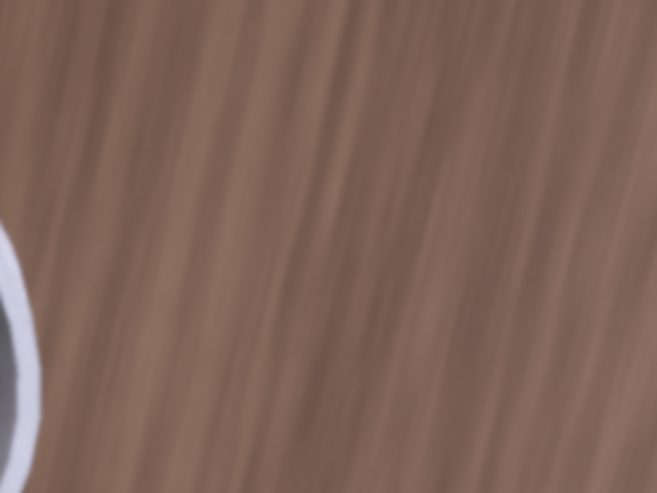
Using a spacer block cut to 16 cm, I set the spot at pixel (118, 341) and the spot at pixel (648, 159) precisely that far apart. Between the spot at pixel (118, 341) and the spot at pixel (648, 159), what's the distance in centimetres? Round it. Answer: 16 cm
